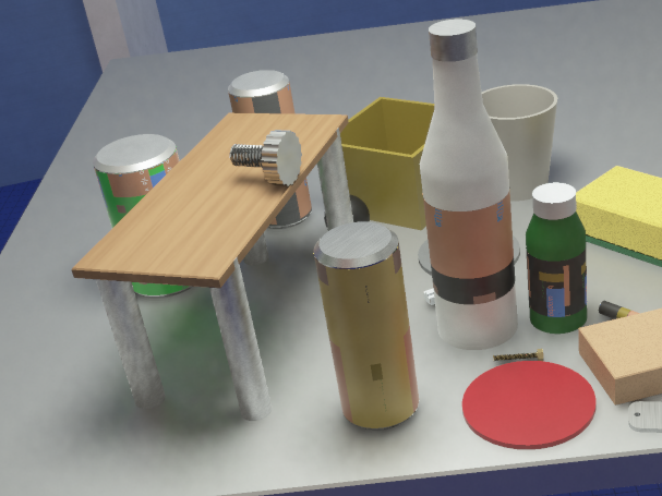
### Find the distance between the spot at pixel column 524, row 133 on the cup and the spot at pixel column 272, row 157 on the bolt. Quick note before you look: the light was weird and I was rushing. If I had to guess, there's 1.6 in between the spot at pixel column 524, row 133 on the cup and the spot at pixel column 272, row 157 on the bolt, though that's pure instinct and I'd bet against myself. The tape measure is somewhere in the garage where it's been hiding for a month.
10.7 in

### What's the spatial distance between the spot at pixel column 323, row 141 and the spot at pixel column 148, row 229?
6.3 in

